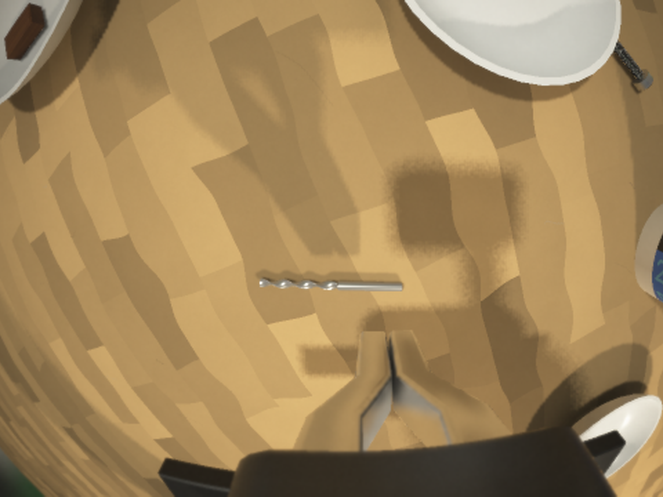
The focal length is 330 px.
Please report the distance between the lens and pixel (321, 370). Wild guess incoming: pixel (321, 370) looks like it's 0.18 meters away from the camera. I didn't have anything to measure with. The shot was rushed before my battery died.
0.154 meters
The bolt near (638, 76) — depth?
0.089 meters
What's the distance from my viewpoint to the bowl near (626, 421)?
0.153 meters
